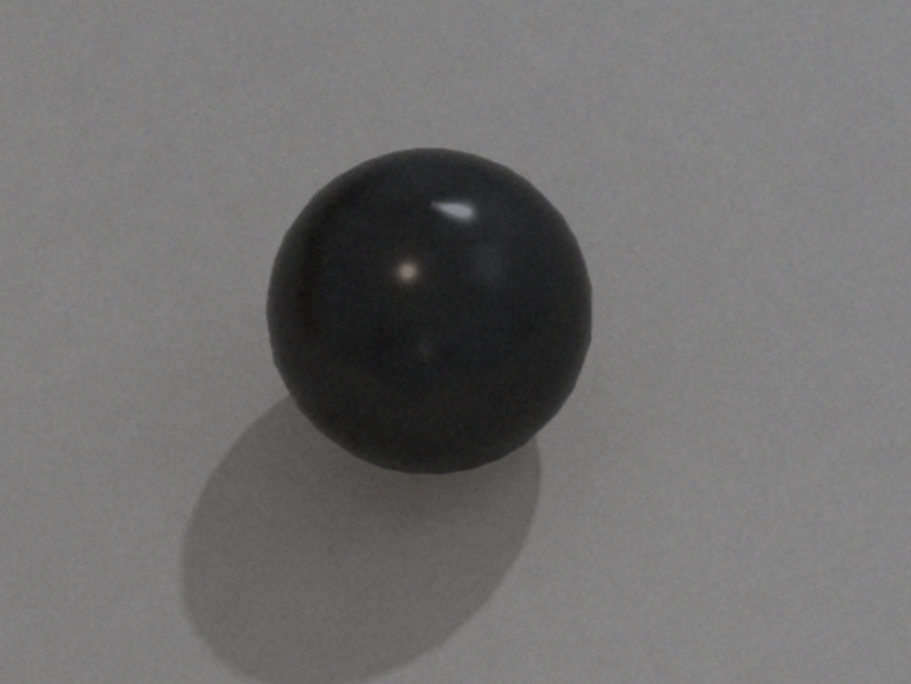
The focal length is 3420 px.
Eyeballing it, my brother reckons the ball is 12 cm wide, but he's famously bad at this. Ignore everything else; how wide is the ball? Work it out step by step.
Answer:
Depth ≈ 40.9 cm
Edge pixels: (313, 195), (543, 425)
Size in pixels = √((543 - 313)² + (425 - 195)²) = 325 px
Actual size = depth × size in pixels / focal length = 40.9 × 325 / 3420 = 3.9 cm
